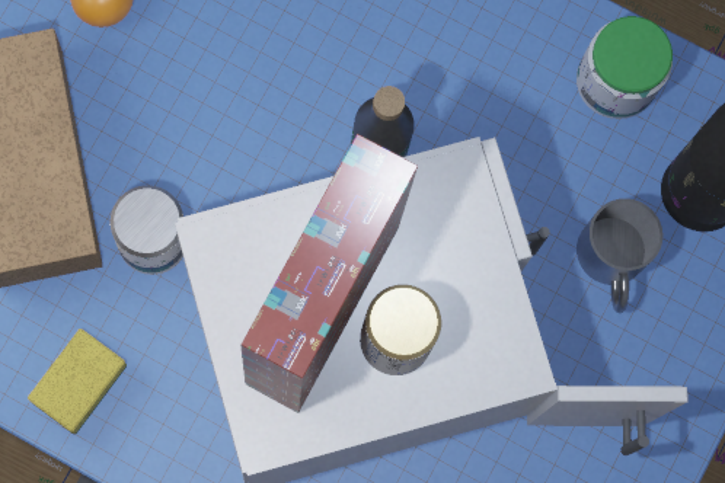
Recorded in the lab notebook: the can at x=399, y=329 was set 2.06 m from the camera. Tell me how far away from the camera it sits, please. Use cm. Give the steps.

Depth = 206.0 cm (your figure)
No estimate is needed, so the answer is 206.0 cm.
